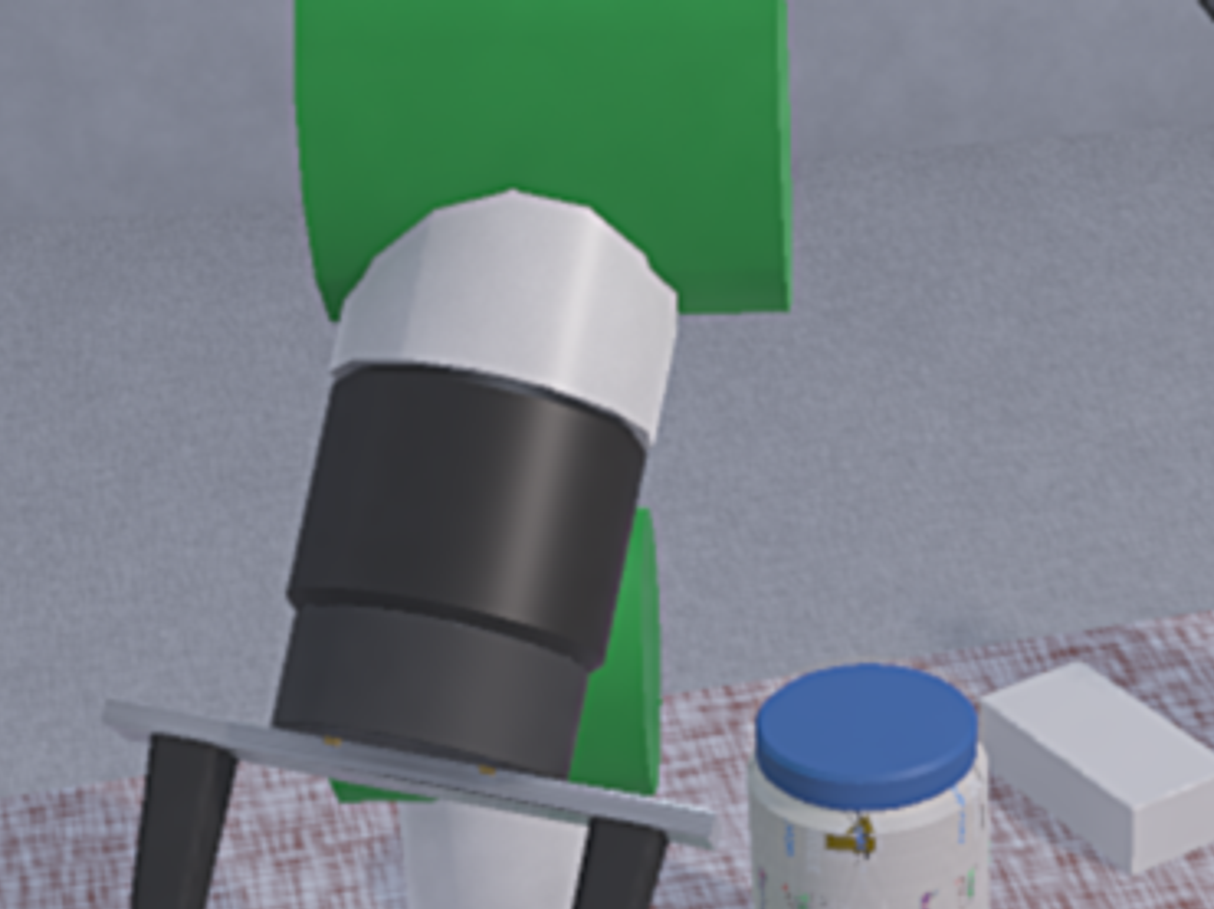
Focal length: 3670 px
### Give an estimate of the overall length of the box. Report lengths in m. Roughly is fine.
0.1 meters.

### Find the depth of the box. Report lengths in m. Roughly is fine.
1.4 meters.

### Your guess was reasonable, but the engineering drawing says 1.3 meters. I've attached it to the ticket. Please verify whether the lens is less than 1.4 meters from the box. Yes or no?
Yes.

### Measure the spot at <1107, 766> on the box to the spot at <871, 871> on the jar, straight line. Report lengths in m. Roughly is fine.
0.2 meters.

